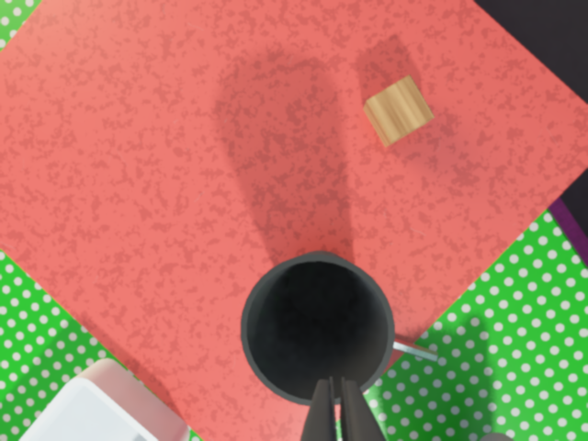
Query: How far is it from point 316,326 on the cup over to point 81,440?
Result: 19 cm
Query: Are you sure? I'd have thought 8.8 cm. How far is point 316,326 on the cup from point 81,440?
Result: 19 cm
